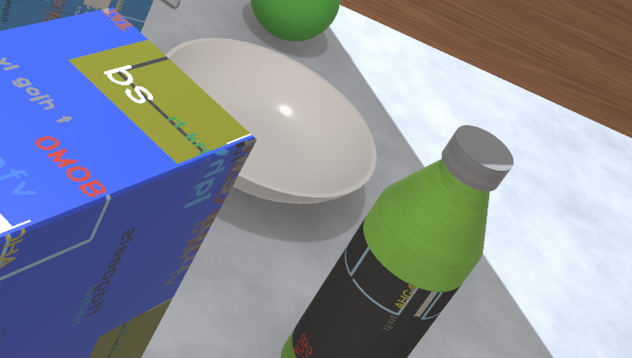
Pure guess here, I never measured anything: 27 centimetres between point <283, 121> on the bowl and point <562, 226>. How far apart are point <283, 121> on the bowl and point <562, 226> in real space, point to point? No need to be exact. Around 23 centimetres.
